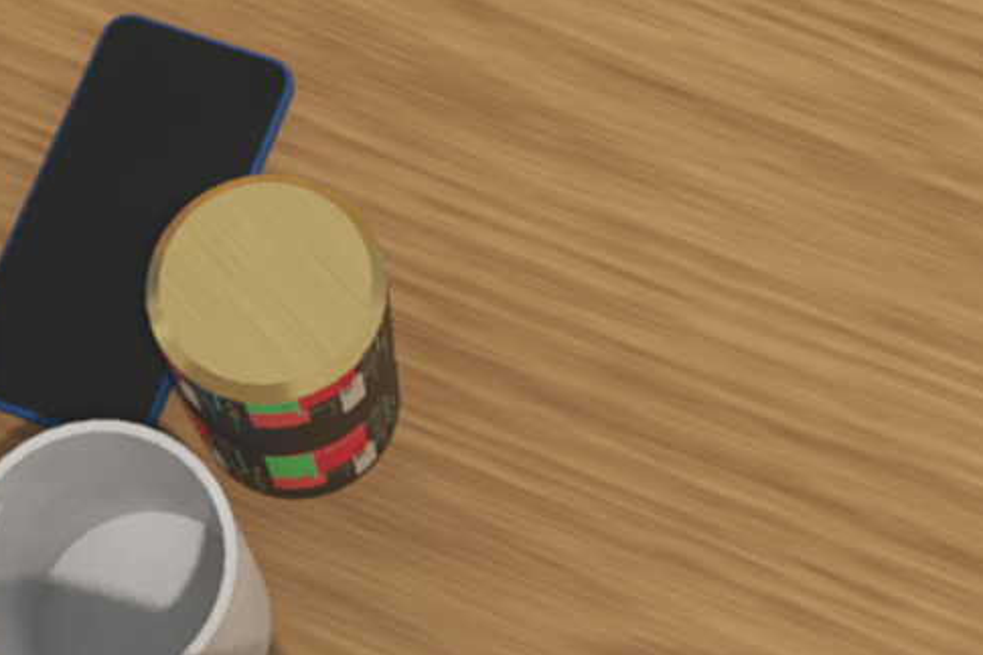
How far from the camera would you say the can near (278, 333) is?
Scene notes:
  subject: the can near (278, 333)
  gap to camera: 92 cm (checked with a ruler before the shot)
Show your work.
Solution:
Depth = 92.0 cm (given)
So the depth is 92.0 cm.
